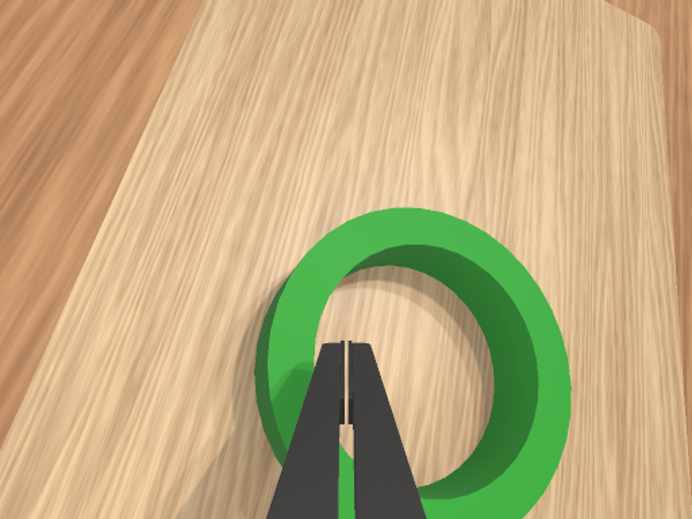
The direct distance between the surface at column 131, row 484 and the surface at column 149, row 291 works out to 2.2 in.
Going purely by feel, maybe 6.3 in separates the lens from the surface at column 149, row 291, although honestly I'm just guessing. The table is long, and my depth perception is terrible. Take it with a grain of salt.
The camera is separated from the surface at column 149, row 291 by 5.8 in.
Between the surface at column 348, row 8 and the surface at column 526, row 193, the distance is 4.5 in.
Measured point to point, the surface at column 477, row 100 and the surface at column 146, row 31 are 5.6 in apart.
